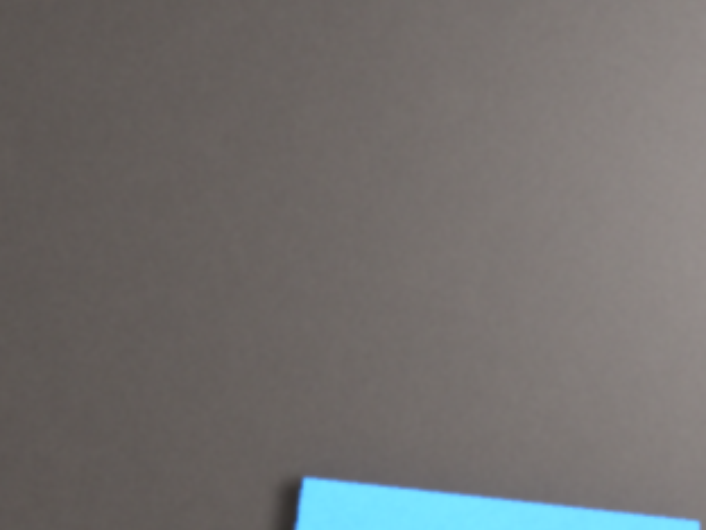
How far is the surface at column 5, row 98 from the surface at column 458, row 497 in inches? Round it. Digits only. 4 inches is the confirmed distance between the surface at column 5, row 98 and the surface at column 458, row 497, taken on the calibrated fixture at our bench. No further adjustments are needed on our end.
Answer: 4
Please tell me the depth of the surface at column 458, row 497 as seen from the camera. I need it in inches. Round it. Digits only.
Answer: 8
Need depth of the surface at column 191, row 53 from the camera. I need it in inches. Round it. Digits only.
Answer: 9
